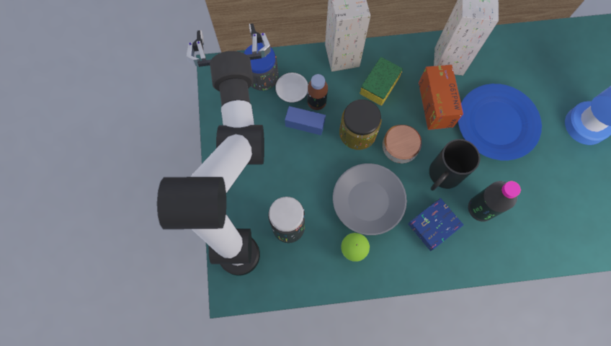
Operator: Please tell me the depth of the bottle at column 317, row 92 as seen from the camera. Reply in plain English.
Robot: It's roughly 41.2in from the lens.
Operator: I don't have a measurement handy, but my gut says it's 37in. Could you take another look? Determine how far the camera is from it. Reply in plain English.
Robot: Its depth is about 41.2in.
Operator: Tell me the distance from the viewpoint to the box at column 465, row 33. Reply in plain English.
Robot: Estimated at 39.1in.
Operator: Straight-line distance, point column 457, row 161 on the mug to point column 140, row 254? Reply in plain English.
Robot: Approximately 51.6in.
